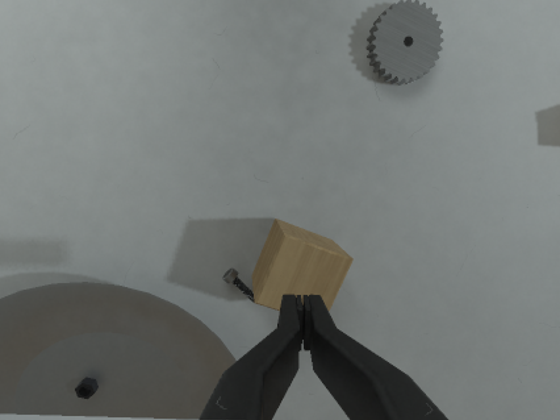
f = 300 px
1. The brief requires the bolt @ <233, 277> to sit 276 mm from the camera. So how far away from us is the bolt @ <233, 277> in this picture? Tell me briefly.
Depth: 223 mm.
